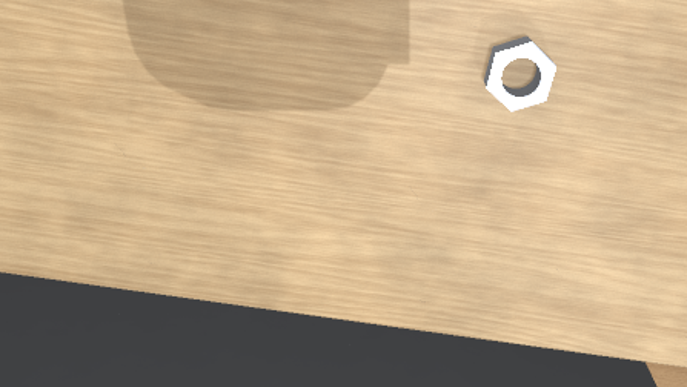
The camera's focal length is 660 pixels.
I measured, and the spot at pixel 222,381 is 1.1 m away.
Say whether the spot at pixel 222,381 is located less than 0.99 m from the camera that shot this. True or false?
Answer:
false
